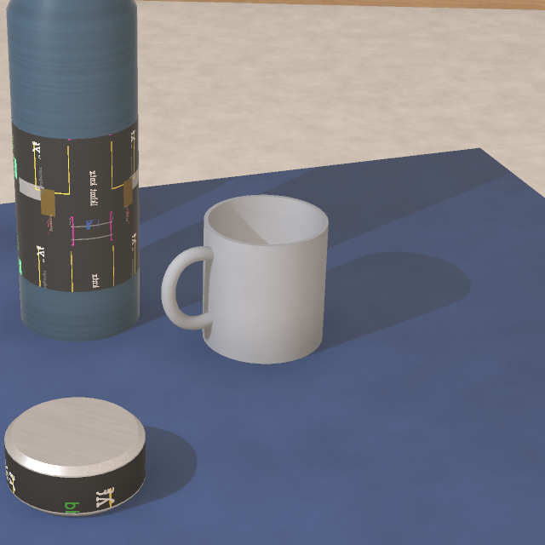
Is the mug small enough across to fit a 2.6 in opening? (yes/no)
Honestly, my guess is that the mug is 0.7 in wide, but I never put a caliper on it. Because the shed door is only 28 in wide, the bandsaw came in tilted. no
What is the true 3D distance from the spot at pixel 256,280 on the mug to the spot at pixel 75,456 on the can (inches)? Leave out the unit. 8.1
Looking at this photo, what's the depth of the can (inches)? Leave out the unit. 34.6
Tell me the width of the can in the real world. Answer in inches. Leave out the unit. 3.3
